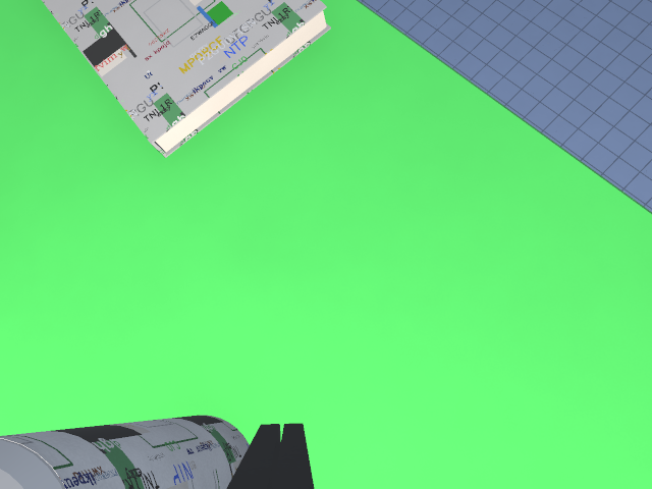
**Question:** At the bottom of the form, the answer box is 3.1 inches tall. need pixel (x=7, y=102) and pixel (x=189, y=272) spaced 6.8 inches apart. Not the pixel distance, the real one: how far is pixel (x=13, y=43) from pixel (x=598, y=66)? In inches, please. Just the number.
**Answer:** 42.4

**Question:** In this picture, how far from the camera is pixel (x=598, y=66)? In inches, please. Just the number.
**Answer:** 40.9

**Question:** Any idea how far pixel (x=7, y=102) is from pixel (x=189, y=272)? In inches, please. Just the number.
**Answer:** 6.7

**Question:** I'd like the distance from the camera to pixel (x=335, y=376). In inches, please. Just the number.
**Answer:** 9.1

